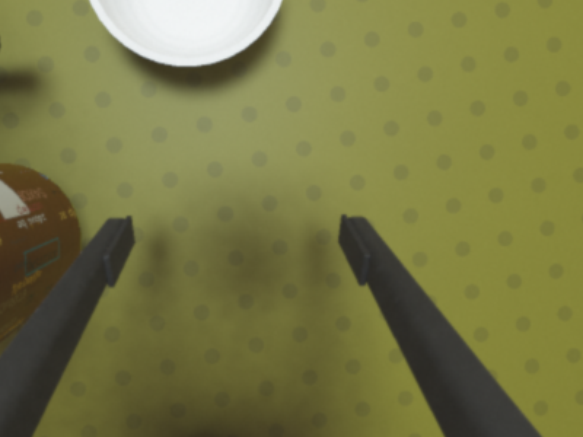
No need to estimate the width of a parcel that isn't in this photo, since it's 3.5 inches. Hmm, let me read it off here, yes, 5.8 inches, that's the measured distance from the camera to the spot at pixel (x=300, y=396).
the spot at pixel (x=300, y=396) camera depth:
5.8 inches
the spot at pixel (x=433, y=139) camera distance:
5.6 inches
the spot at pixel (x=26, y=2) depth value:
4 inches
